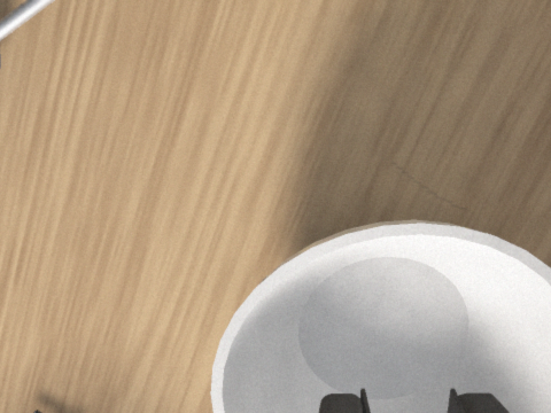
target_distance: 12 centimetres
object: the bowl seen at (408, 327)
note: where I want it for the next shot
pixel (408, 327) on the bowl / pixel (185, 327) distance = 7 centimetres
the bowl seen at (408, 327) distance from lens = 19 centimetres
